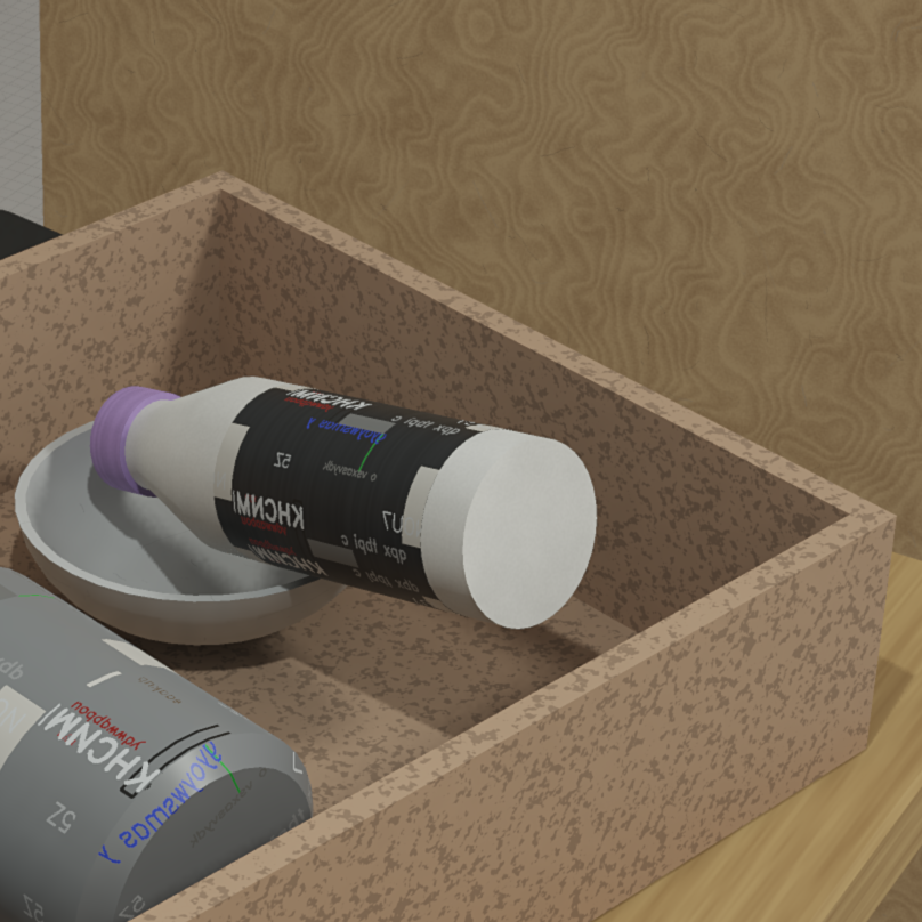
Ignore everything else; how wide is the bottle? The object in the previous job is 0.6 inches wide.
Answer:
1.9 inches.
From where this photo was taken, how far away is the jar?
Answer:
33.4 inches.
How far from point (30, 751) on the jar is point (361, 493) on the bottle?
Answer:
5 inches.
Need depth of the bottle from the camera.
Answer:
36.6 inches.
